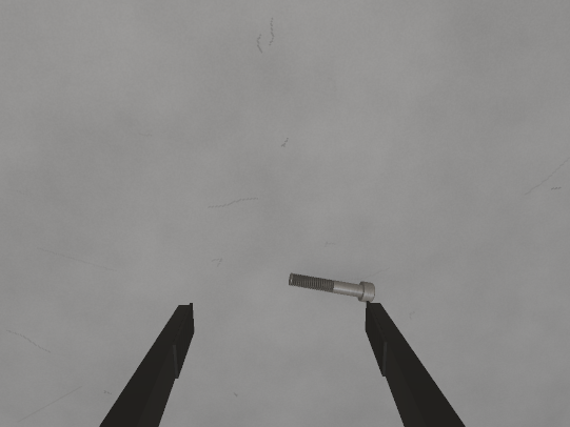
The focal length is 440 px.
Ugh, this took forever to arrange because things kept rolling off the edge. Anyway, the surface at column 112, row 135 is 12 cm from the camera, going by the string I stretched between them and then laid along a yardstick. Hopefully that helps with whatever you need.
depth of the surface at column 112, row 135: 12 cm
